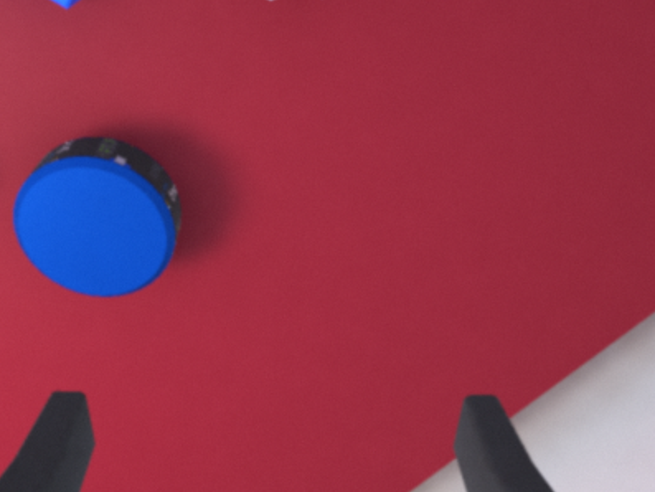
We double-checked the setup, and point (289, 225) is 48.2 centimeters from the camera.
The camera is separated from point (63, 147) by 42.2 centimeters.
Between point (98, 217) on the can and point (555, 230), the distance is 32.7 centimeters.
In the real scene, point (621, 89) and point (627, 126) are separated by 2.7 centimeters, point to point.
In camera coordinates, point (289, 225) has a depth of 48.2 centimeters.
